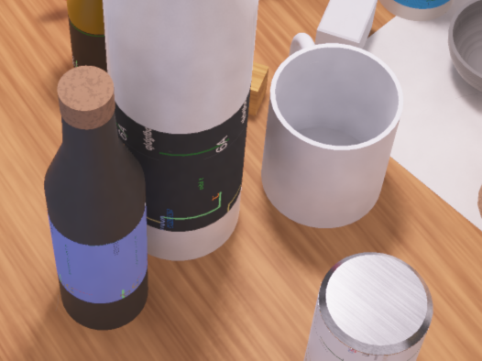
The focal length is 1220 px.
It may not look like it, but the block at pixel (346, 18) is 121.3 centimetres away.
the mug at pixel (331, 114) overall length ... 17.2 centimetres
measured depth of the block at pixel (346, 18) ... 121.3 centimetres
